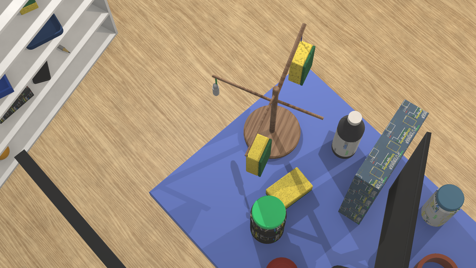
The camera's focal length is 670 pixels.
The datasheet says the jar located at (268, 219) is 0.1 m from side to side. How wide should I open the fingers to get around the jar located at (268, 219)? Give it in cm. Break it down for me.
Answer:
Physical size = 10.0 cm (given)
No estimate is needed, so the answer is 10.0 cm.
